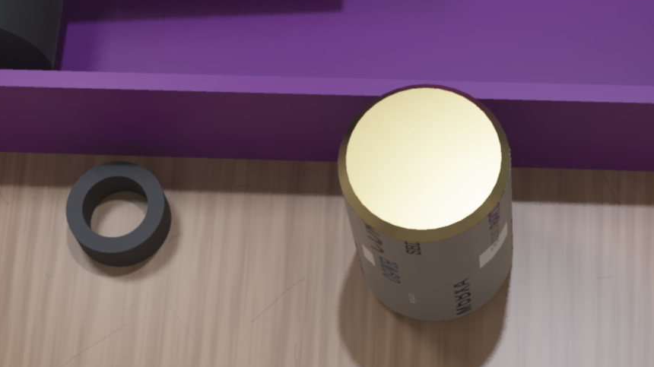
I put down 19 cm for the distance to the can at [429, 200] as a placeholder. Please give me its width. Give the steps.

Distance from the camera: about 78.8 cm
Endpoints: (350, 221), (511, 183)
Size in the image = sqrt((511 - 350)^2 + (221 - 183)^2) = 165 px
Focal length: about 1840 px
Physical size = distance from the camera * size in the image / focal length = 78.8 * 165 / 1840 = 7.1 cm
